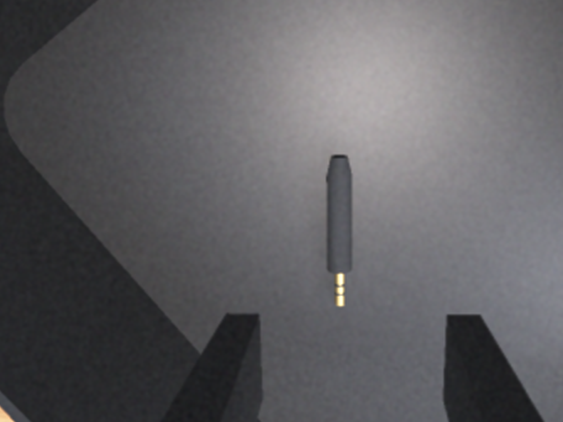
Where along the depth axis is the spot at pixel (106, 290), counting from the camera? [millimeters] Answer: 183
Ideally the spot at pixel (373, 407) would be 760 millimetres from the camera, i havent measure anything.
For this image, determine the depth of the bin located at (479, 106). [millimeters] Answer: 159
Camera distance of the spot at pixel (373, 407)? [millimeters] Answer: 202
